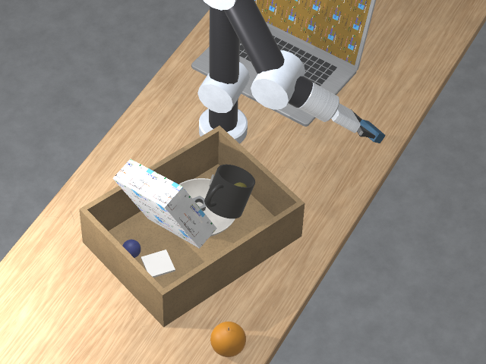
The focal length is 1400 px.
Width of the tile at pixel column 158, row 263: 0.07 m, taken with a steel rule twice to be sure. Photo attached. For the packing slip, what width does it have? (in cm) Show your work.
Actual size = 7.0 cm (from the question)
There's nothing to calculate: the width is 7.0 cm.
